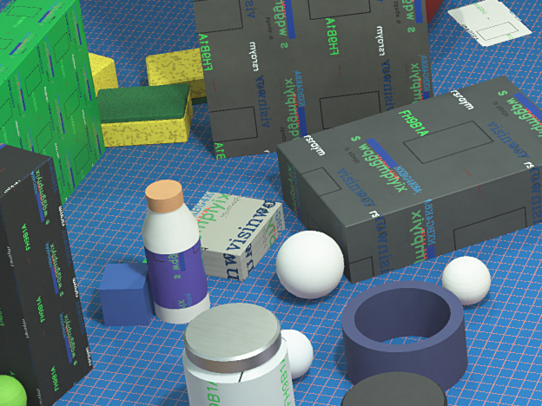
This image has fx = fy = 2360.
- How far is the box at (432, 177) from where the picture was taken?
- 2 meters
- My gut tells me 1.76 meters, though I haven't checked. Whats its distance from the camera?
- 2 meters
